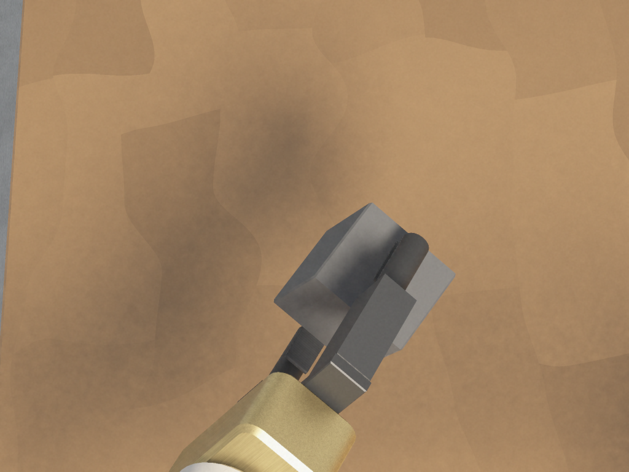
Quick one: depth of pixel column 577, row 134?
Around 1128 millimetres.
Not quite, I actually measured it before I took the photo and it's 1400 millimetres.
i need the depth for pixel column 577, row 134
Based on your figure, 1400 millimetres.
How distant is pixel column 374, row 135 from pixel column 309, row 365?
I get 343 millimetres.
